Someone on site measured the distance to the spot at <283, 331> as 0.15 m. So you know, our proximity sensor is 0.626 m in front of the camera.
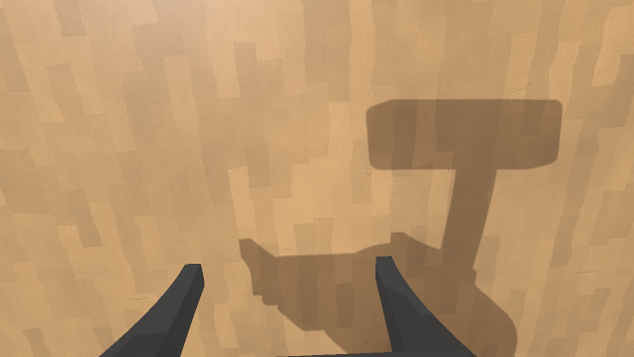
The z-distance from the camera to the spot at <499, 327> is 0.153 m.
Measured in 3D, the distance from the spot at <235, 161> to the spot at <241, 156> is 0.003 m.
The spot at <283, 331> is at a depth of 0.15 m.
